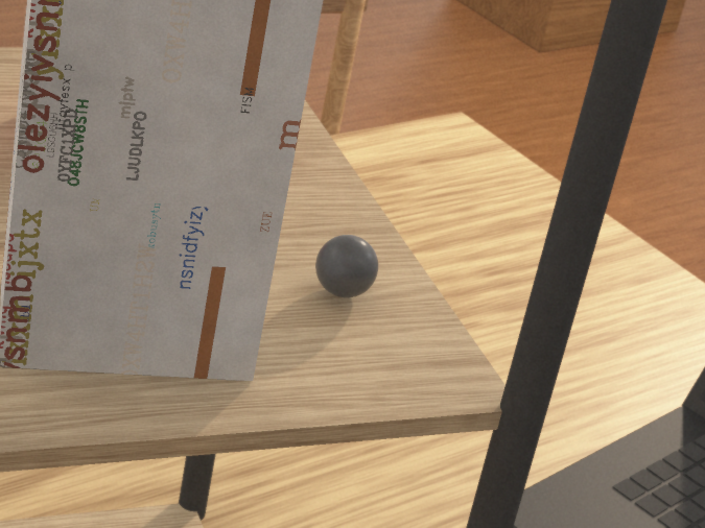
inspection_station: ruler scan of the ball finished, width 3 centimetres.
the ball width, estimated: 3 centimetres
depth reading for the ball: 80 centimetres
